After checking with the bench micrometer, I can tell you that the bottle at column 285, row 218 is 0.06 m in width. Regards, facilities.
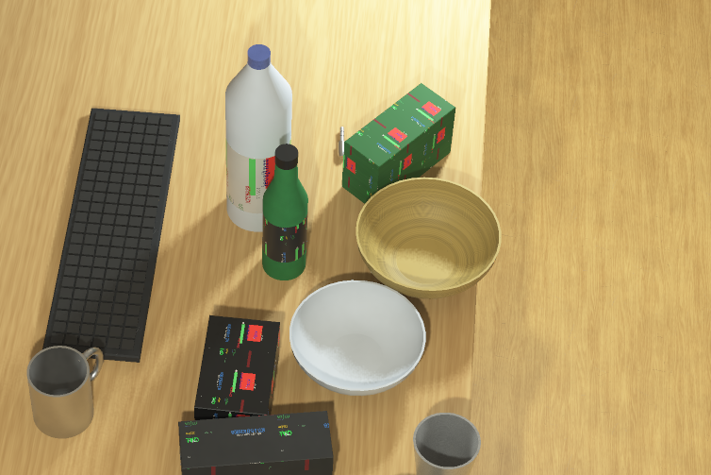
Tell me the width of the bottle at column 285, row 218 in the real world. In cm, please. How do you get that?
Real size ≈ 6.0 cm (given)
Answer: 6.0 cm
